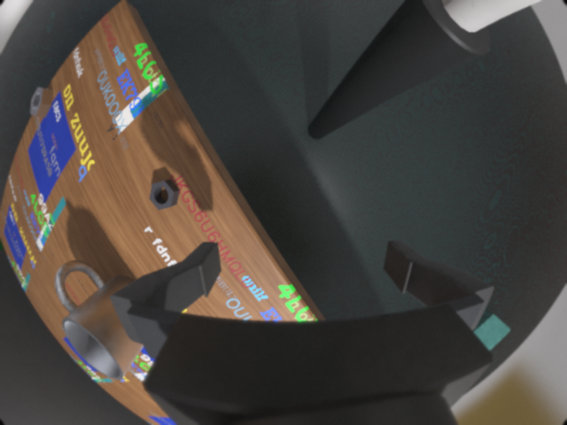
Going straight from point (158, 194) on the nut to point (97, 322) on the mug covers 11 cm.
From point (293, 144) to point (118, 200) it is 91.9 cm.
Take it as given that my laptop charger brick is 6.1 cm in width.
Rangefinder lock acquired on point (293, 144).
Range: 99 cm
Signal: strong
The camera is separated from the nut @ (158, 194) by 14.2 cm.
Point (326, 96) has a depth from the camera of 93.4 cm.
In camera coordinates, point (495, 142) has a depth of 95.1 cm.
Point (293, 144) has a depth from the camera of 99 cm.
